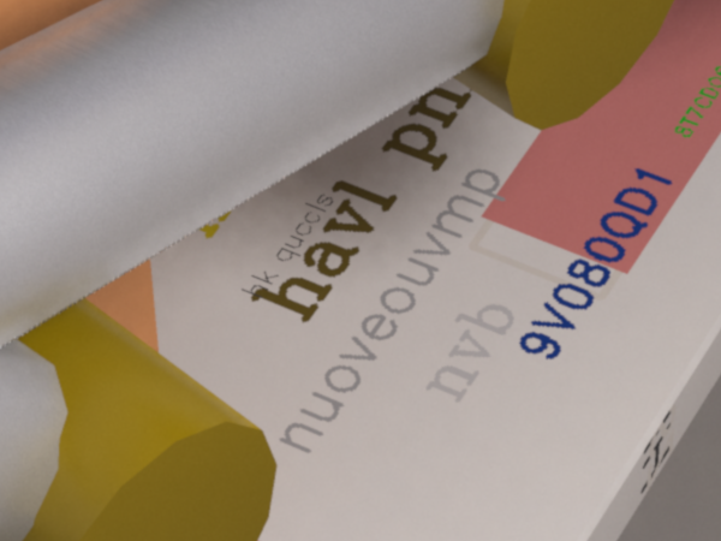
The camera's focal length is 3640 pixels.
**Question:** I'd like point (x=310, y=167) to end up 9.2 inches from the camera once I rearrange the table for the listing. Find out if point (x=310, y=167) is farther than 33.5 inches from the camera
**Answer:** yep

